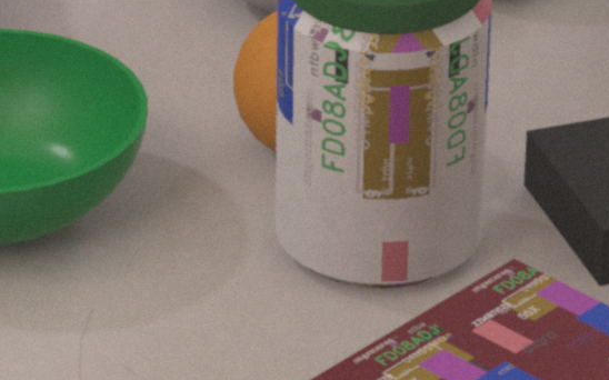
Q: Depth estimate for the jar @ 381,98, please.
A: 4.2 feet
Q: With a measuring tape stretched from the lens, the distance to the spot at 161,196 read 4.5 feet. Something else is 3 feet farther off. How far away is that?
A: 7.5 feet
